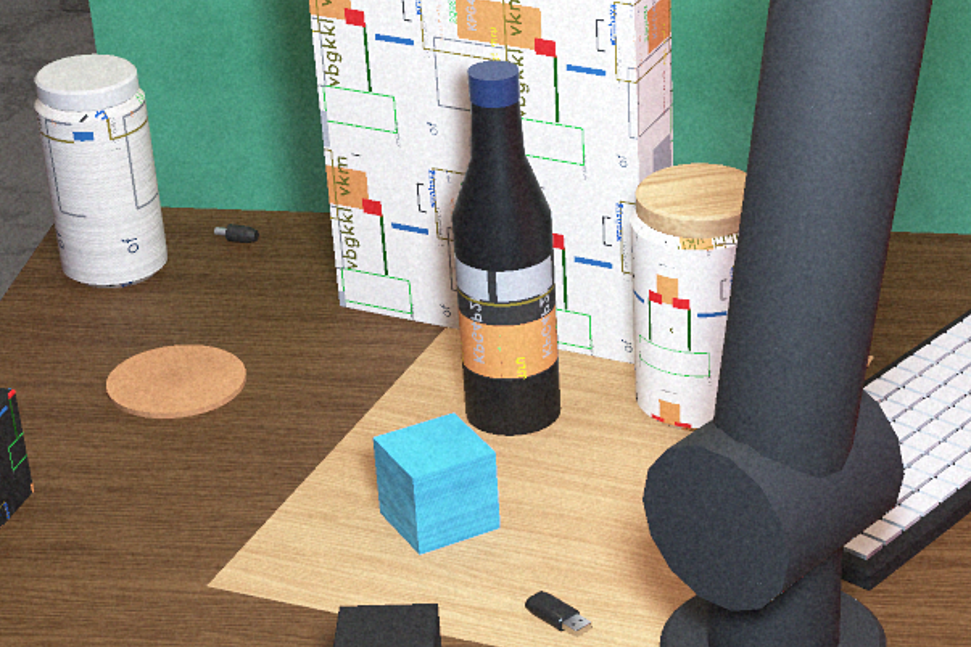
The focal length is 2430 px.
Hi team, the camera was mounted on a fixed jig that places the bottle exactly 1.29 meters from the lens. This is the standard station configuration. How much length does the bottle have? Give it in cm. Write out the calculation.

Distance from the camera = 129.0 cm (given)
Endpoints: (493, 60), (513, 434)
Apparent span = sqrt((513 - 493)**2 + (434 - 60)**2) = 375 px
True span = distance from the camera * apparent span / focal length = 129.0 * 375 / 2430 = 19.9 cm
